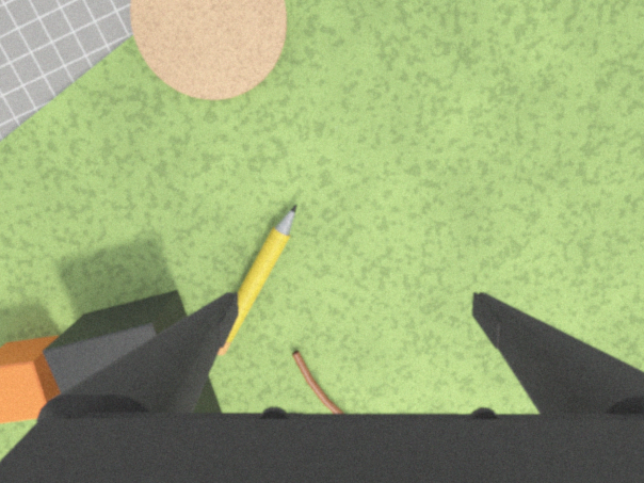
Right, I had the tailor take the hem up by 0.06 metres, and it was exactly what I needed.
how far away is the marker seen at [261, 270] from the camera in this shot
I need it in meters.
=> 0.31 metres
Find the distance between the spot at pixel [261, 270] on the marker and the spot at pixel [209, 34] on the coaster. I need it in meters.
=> 0.14 metres
